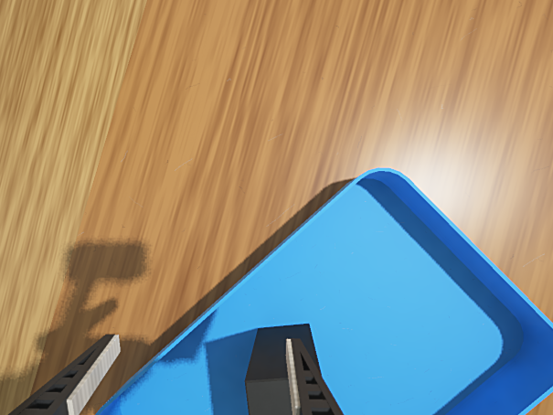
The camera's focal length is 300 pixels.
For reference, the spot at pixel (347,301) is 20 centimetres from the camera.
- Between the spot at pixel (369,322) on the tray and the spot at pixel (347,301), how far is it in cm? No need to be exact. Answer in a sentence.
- From the spot at pixel (369,322) on the tray to the spot at pixel (347,301) it is 2 centimetres.
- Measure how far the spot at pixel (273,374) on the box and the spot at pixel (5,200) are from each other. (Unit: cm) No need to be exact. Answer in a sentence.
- The vector from the spot at pixel (273,374) on the box to the spot at pixel (5,200) has a length of 24 centimetres.
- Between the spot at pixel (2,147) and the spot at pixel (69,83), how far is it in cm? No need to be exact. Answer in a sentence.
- Measured point to point, the spot at pixel (69,83) and the spot at pixel (2,147) are 7 centimetres apart.
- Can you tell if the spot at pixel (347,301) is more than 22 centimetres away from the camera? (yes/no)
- No.
